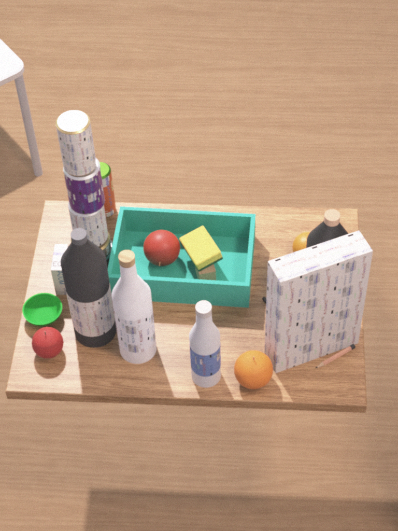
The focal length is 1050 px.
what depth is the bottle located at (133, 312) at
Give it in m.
2.02 m
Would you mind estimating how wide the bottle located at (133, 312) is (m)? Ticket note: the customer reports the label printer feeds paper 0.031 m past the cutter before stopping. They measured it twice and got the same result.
0.07 m
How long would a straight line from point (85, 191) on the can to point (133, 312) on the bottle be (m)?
0.28 m
